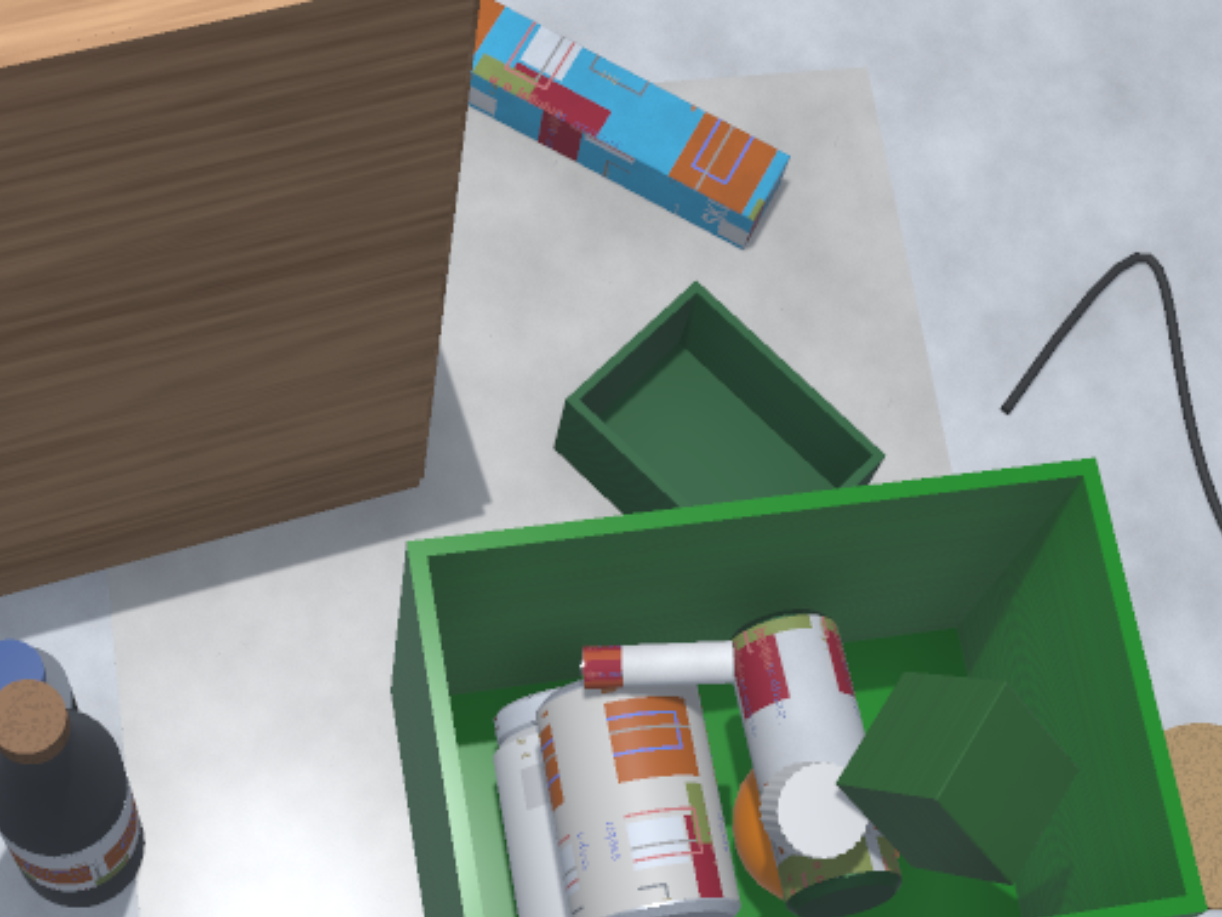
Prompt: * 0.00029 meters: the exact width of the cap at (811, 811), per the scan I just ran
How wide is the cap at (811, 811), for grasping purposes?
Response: I think there's been a mix-up: it looks like 0.035 meters, not 0.00029 meters.

